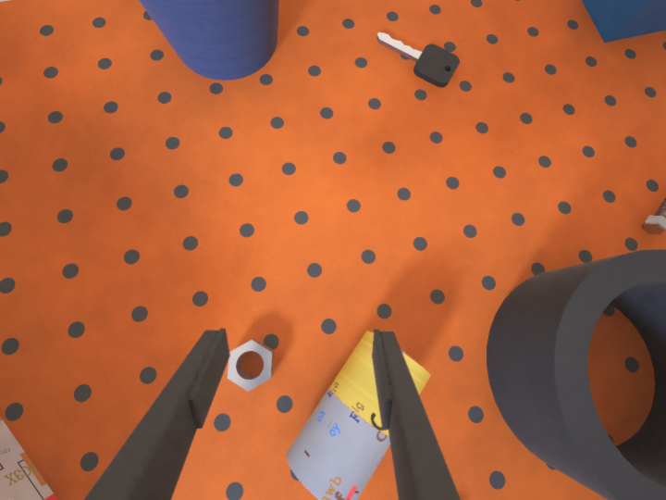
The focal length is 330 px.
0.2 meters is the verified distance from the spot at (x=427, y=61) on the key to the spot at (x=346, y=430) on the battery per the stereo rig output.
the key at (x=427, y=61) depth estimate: 0.2 meters
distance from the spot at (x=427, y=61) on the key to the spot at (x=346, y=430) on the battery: 0.2 meters
